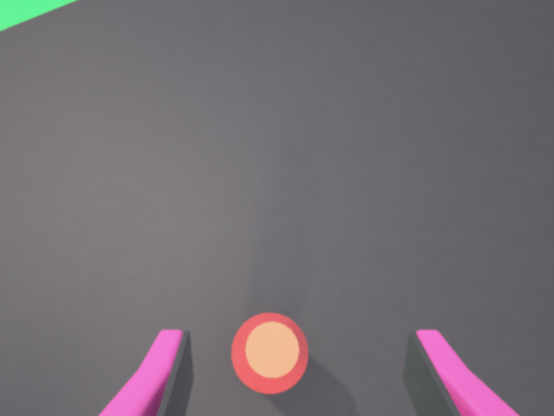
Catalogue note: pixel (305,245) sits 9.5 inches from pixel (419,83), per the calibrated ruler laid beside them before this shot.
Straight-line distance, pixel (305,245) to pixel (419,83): 9.5 inches.
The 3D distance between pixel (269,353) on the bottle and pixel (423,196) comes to 10.5 inches.
